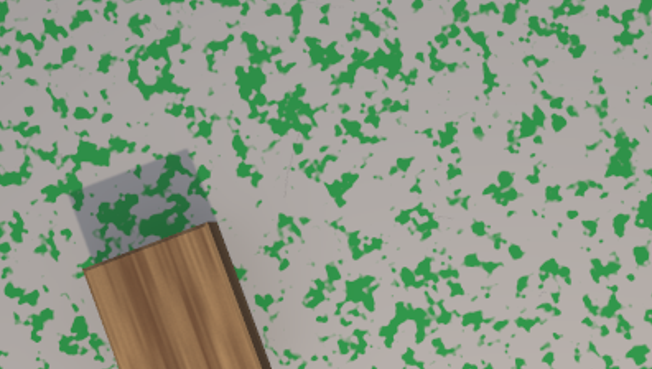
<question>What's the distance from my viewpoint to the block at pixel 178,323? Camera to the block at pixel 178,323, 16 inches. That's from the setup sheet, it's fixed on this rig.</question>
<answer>16 inches</answer>
